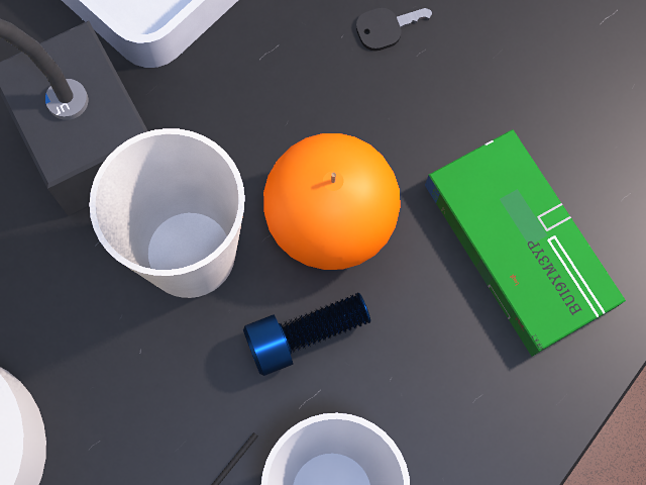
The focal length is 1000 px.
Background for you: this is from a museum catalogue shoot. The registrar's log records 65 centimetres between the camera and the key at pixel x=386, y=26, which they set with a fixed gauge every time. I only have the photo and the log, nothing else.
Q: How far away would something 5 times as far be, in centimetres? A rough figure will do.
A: 325 centimetres
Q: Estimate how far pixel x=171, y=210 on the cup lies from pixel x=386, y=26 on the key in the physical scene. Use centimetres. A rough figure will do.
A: 19 centimetres
